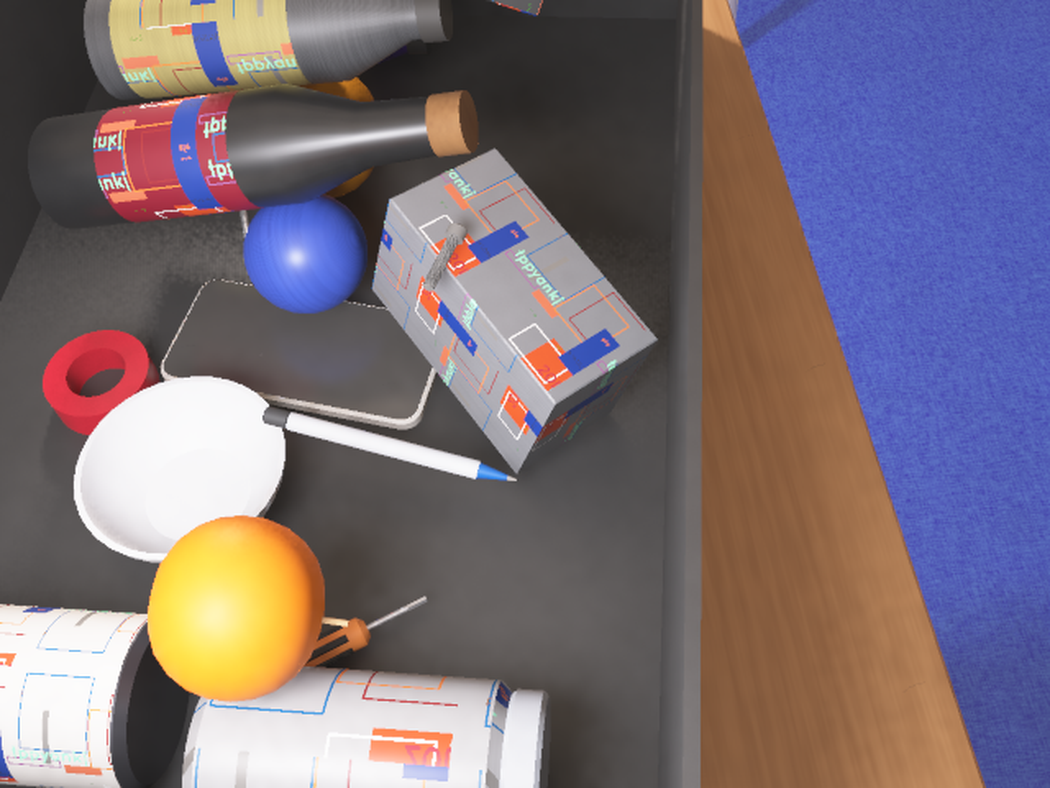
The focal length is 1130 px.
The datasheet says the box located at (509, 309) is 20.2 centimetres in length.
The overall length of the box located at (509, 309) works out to 20.2 centimetres.
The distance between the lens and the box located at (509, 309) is 71.2 centimetres.
